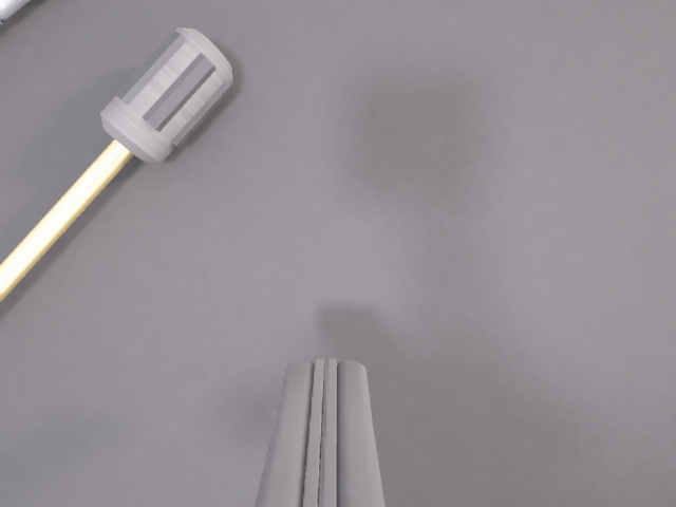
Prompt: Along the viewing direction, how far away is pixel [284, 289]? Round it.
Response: 14 centimeters

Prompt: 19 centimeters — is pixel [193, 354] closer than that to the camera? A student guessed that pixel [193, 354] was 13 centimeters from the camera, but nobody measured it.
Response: Yes

